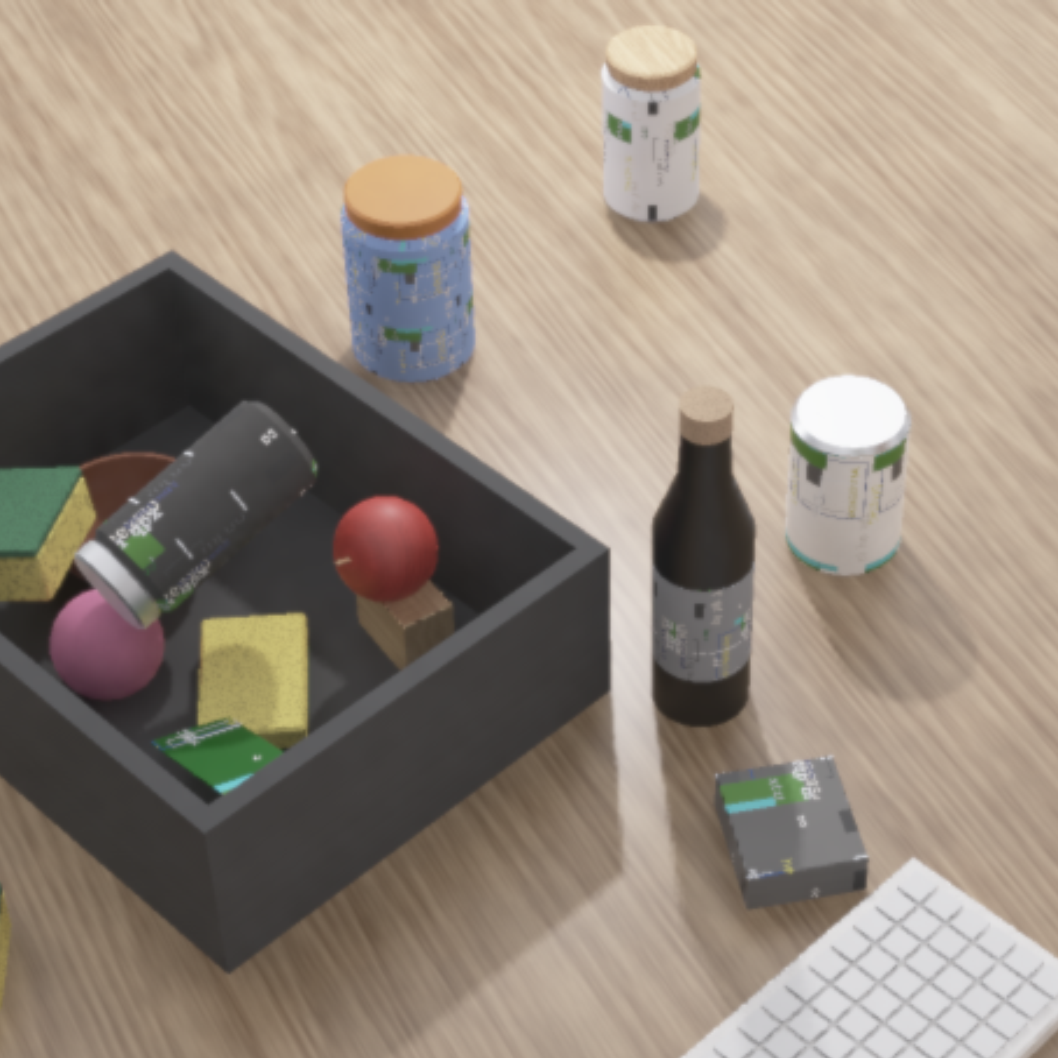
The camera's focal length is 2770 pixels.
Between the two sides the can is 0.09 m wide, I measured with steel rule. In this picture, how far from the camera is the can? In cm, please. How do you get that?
Real span ≈ 9.0 cm (from the question)
Edge pixels: (788, 473), (904, 479)
Apparent span = √((904 - 788)² + (479 - 473)²) = 116 px
Depth = focal length · real span / apparent span = 2770 · 9.0 / 116 = 214.9 cm
